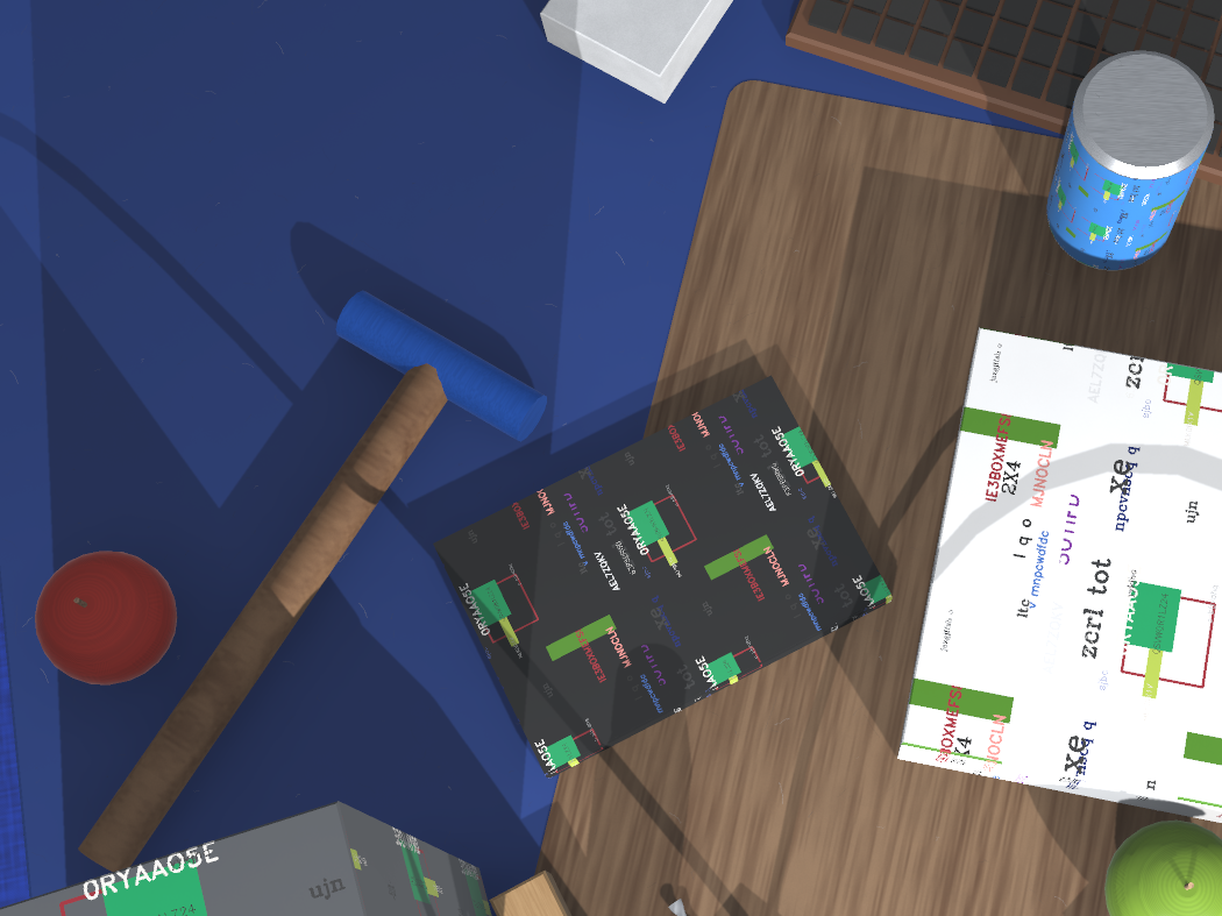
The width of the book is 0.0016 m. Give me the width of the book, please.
That 0.0016 m doesn't fit this picture. I'd estimate 0.13 m.
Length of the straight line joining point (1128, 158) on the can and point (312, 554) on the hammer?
0.434 m
